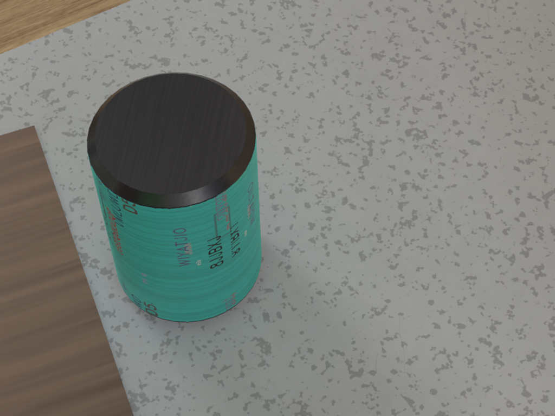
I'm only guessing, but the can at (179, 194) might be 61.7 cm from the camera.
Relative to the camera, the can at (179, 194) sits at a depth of 50.6 cm.
